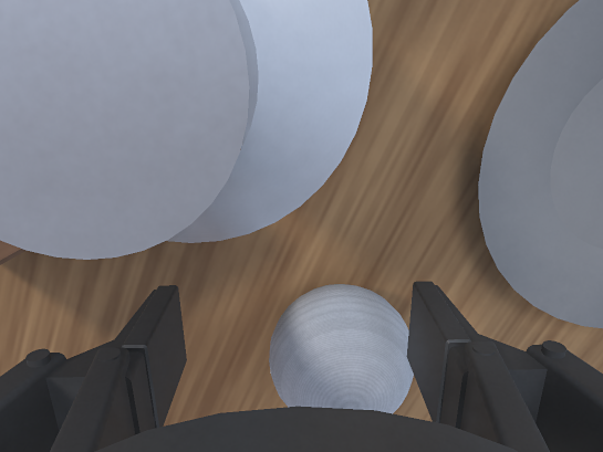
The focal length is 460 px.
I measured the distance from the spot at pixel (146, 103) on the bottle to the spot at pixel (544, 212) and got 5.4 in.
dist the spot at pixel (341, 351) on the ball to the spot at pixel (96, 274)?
Roughly 3.3 in.
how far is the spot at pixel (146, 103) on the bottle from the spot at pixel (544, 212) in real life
5.4 in.
